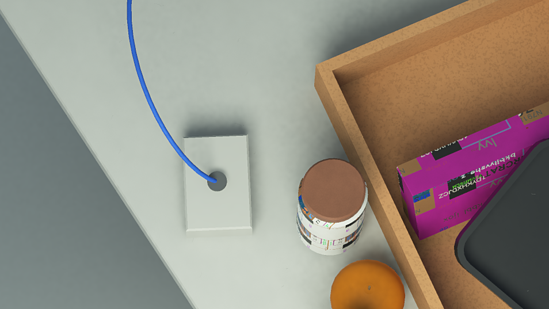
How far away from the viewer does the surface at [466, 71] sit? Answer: Approximately 2.94 meters
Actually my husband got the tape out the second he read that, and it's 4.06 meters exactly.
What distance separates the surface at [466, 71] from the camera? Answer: 4.06 meters
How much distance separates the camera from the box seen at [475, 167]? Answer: Approximately 3.88 meters
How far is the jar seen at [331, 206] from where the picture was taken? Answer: Approximately 3.8 meters
